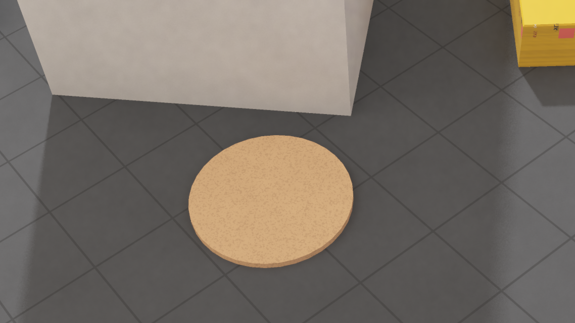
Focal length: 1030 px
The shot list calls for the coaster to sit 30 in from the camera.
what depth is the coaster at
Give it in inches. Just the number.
24
